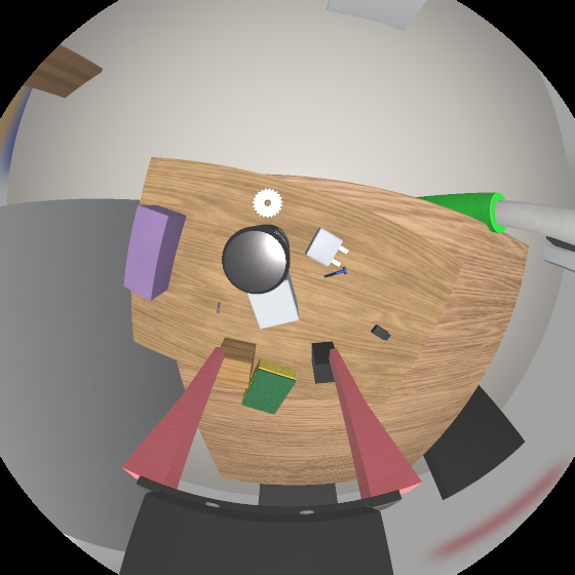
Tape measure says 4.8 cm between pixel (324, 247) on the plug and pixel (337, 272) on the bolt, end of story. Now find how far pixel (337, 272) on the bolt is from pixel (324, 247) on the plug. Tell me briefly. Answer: No need to estimate: it's 4.8 cm.
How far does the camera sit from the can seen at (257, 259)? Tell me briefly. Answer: 18.7 cm.
